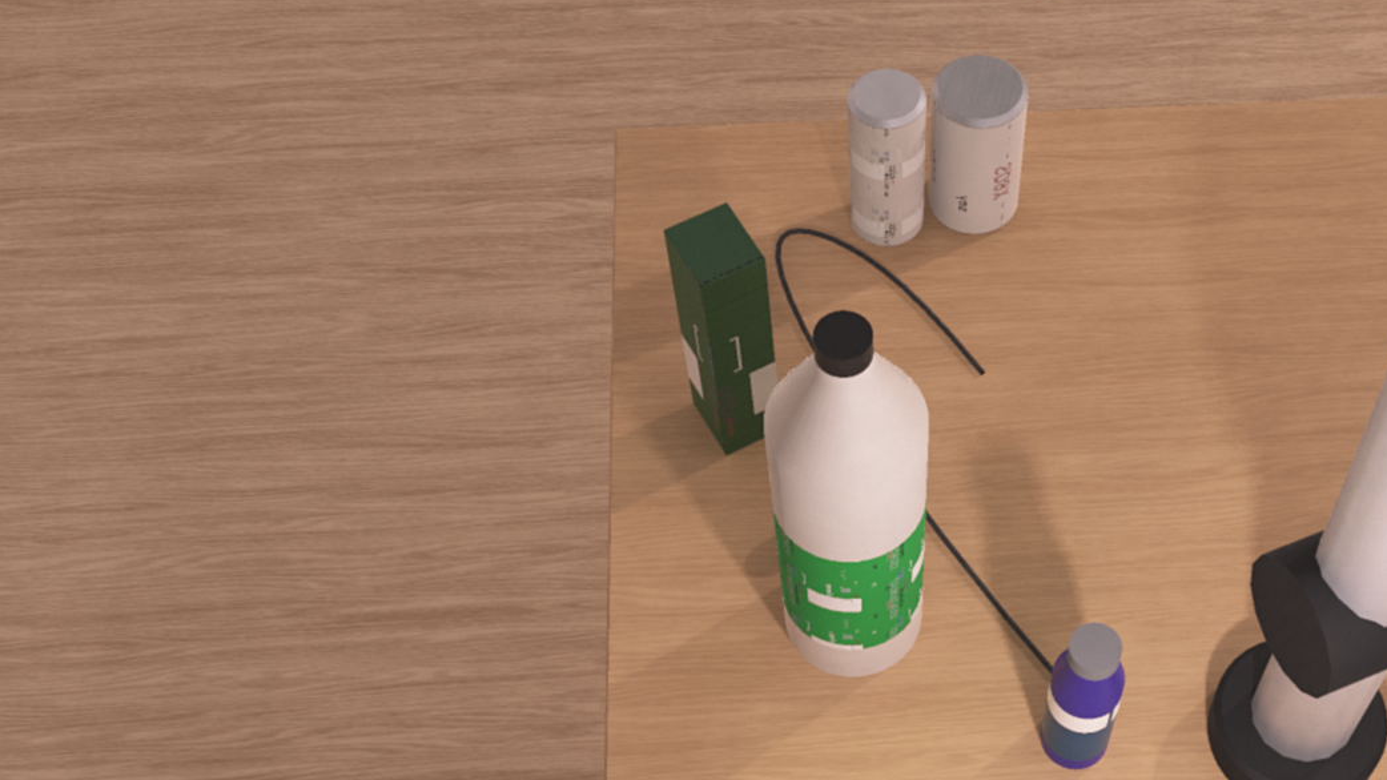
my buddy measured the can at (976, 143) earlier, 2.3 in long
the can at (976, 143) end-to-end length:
2.3 in
